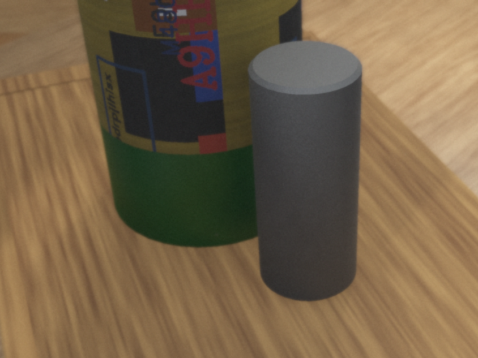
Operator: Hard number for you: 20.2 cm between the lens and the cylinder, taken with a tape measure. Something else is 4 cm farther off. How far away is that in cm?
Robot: 24.2 cm
